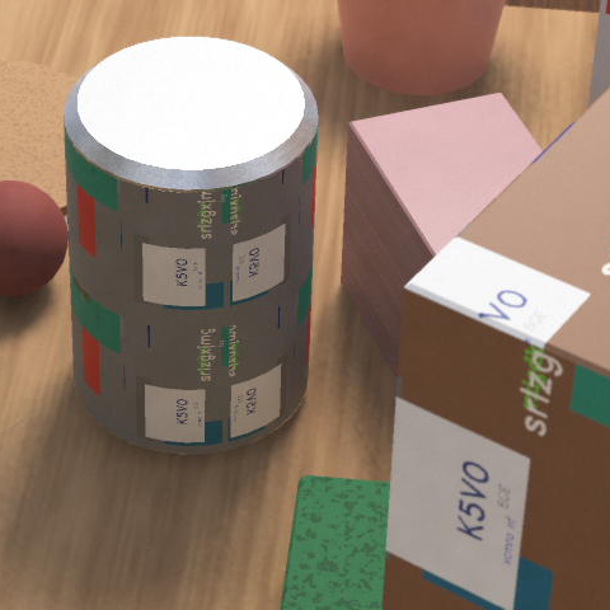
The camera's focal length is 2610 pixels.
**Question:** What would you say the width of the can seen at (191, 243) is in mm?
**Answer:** about 72 millimetres

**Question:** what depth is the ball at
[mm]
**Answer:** about 831 millimetres

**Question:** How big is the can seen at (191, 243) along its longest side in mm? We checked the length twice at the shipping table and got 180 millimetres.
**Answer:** 180 millimetres

